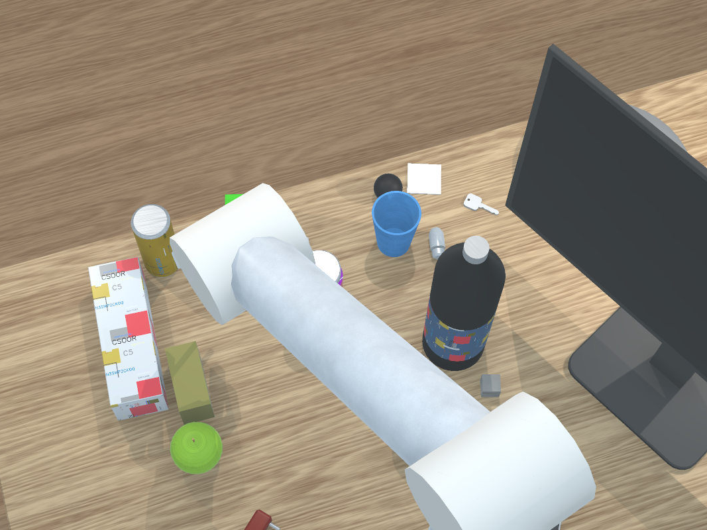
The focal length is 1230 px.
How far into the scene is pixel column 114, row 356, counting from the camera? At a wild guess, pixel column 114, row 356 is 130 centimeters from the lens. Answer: 164.2 centimeters
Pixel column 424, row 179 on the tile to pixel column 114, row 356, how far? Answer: 52.9 centimeters
